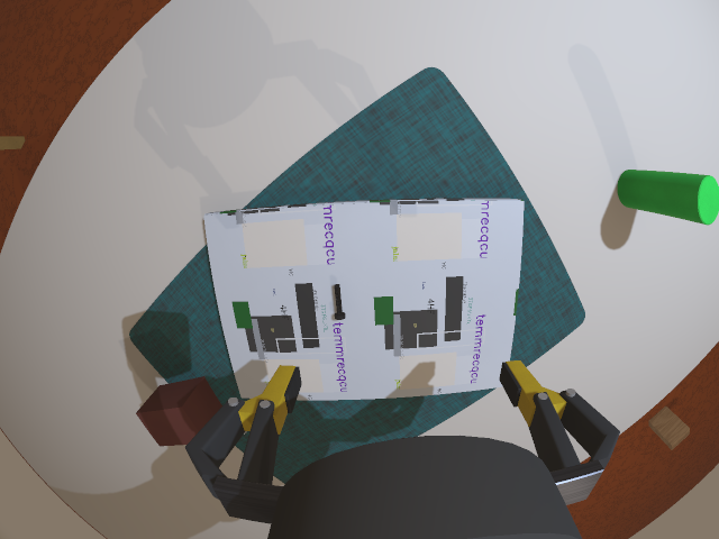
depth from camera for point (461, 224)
20.6 cm

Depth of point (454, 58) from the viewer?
18.6 cm

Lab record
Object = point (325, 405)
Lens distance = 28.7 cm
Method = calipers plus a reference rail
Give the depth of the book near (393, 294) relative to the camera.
24.2 cm

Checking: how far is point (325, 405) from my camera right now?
28.7 cm

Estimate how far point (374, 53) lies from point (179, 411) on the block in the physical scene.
32.8 cm

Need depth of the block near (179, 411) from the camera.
23.8 cm

